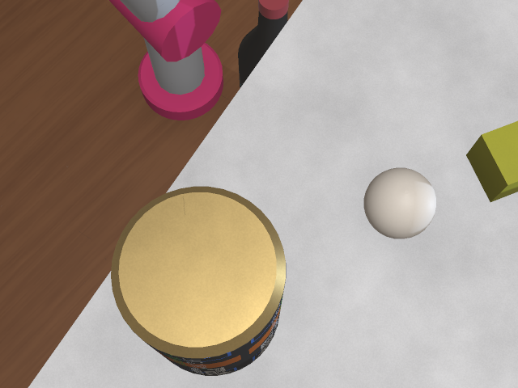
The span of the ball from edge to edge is 39 mm.
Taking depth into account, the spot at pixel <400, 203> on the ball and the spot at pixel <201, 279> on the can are 134 mm apart.
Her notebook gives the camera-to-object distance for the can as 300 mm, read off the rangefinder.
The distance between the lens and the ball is 383 mm.
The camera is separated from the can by 300 mm.
